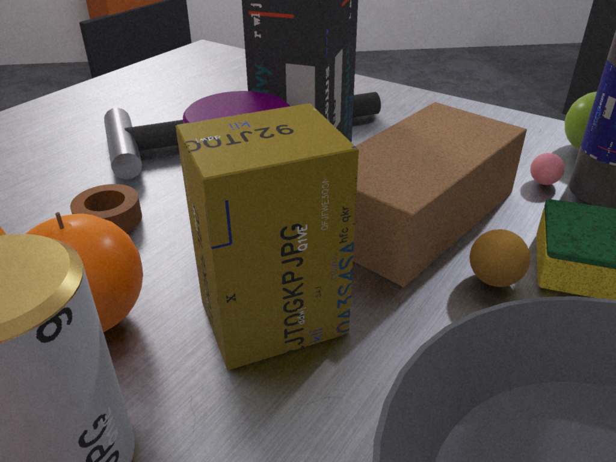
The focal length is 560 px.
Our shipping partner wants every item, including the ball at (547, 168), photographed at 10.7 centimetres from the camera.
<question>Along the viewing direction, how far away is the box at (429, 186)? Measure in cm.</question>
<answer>38.6</answer>
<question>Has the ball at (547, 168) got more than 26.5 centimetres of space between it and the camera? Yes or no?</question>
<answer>yes</answer>
